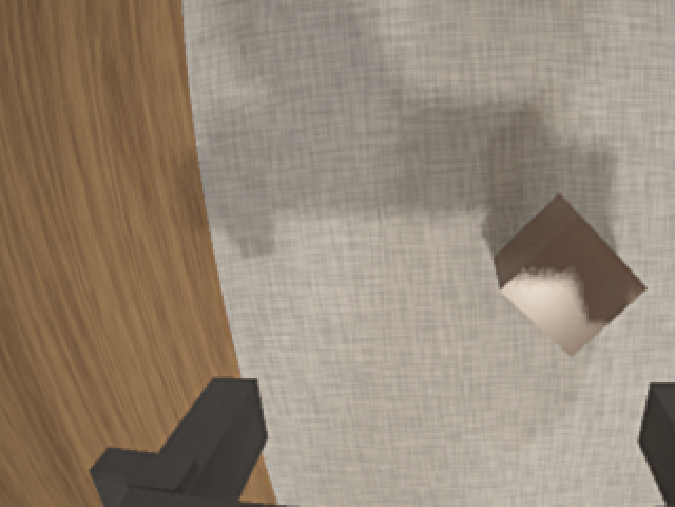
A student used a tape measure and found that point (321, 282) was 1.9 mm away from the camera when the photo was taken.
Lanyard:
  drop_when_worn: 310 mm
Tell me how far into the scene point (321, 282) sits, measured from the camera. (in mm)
That 1.9 mm doesn't fit this picture. I'd estimate 224 mm.
